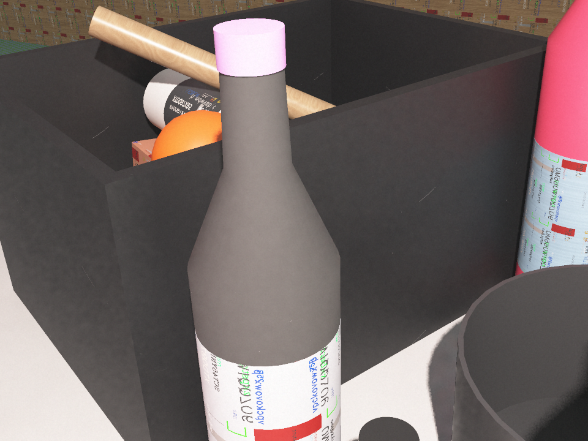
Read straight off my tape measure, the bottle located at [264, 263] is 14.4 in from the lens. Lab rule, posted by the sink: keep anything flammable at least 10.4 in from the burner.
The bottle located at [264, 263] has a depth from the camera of 14.4 in.
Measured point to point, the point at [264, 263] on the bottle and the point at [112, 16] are 14.8 in apart.
